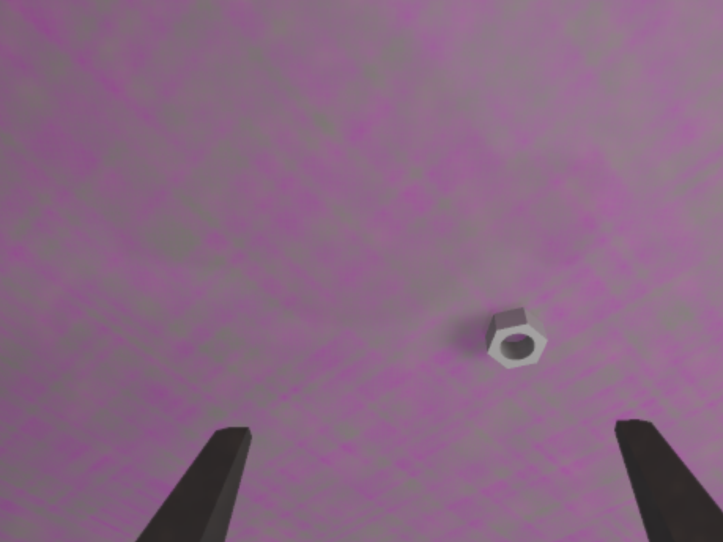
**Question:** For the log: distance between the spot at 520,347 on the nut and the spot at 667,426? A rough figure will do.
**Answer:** Around 7 cm.

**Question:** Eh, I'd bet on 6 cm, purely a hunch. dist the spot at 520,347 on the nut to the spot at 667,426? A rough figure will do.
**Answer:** 7 cm

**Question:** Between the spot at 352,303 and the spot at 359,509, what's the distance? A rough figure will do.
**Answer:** Estimated: 11 cm.

